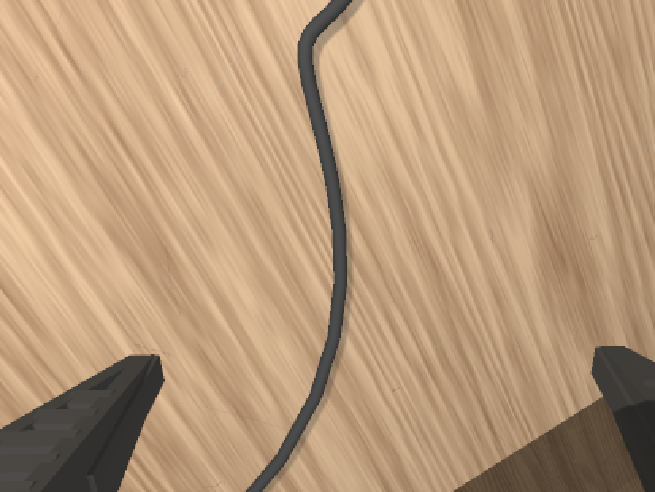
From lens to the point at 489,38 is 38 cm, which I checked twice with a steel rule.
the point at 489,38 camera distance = 38 cm.
